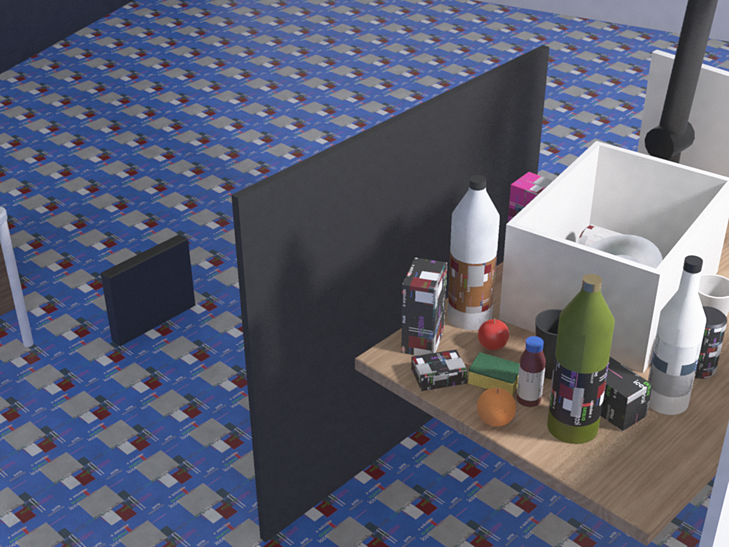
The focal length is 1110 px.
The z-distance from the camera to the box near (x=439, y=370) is 2 metres.
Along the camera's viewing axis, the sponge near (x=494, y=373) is 2 metres out.
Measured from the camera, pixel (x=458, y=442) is 2.9 metres away.
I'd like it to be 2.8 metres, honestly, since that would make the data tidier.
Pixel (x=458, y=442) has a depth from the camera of 2.9 metres.
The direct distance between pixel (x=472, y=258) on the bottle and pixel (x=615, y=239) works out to 0.4 metres.
